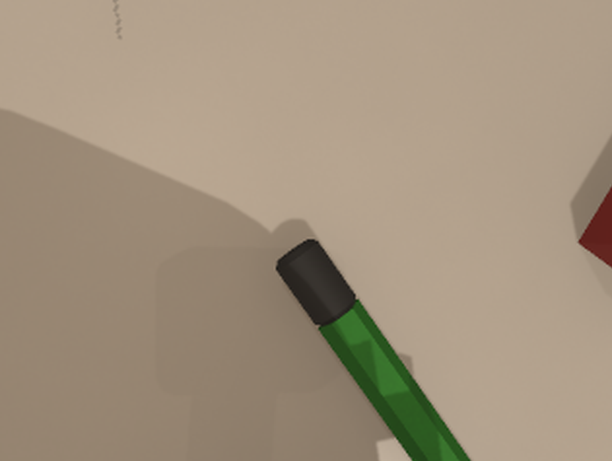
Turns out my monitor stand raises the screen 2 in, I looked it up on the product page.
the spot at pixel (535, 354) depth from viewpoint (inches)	5.2
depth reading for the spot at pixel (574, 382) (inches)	5.3
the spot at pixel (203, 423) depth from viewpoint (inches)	4.9
